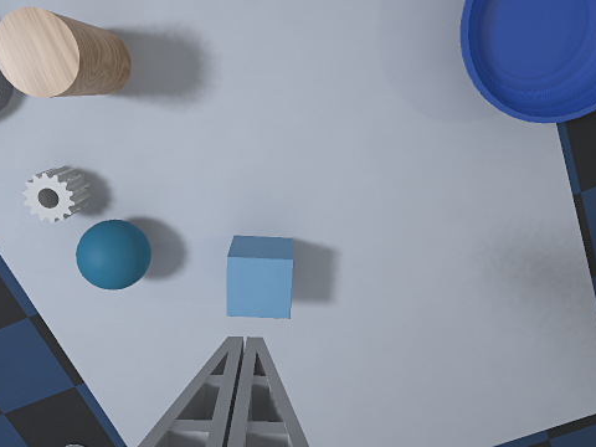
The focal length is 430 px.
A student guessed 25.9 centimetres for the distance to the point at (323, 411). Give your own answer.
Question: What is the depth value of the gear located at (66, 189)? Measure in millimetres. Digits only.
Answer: 229

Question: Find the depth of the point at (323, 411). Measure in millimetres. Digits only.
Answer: 304

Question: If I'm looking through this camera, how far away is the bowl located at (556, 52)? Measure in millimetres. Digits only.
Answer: 235

